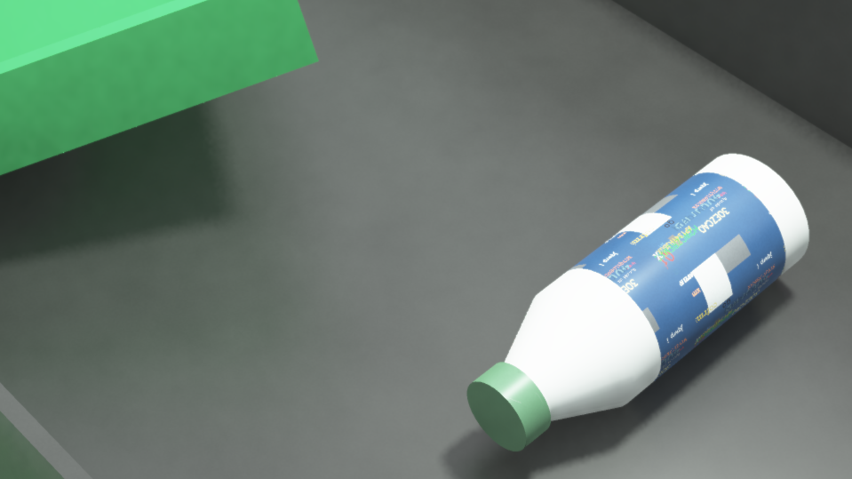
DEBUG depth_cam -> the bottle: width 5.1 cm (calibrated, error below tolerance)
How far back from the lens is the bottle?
approx. 64.9 cm
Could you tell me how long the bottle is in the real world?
approx. 15.7 cm
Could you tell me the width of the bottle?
5.1 cm
